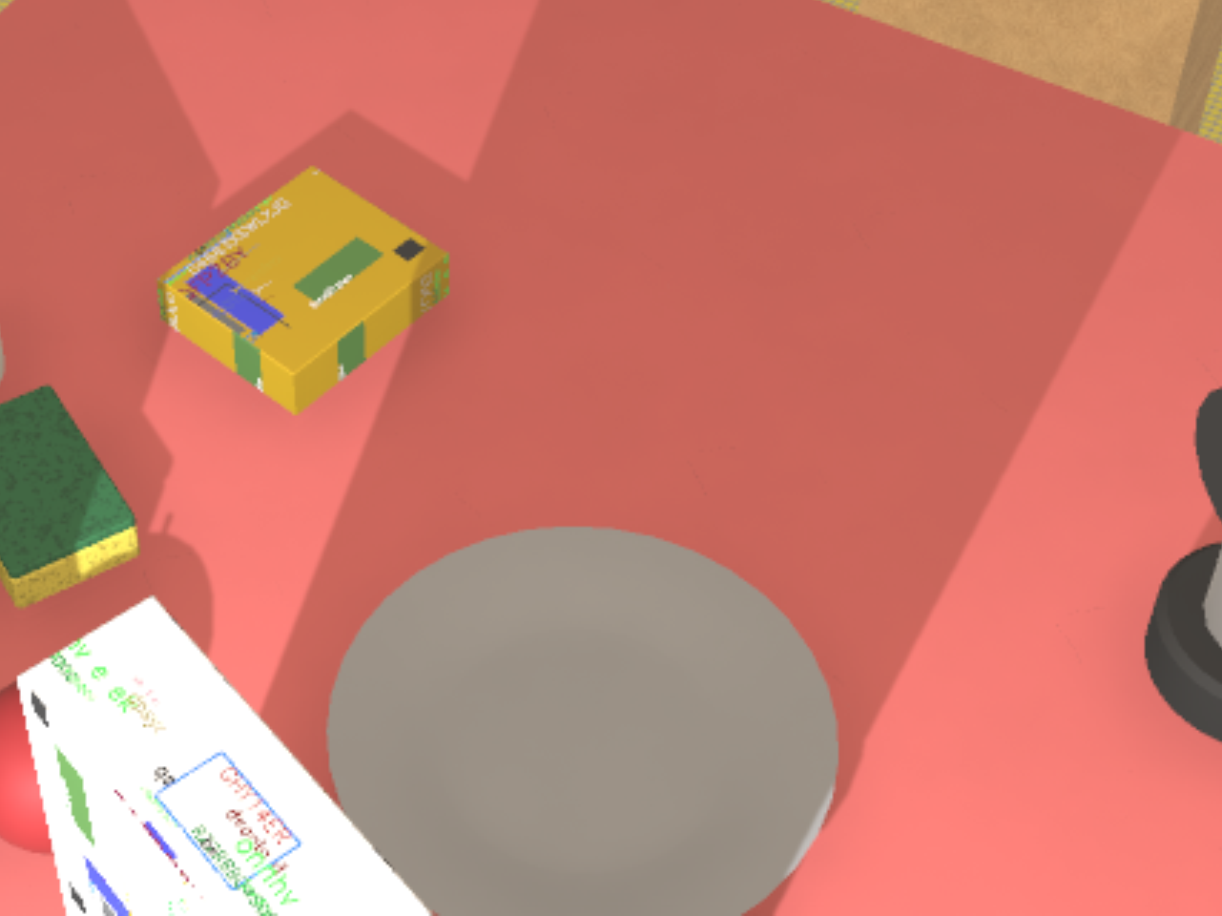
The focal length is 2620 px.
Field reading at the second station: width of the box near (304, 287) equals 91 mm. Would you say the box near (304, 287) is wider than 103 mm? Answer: no
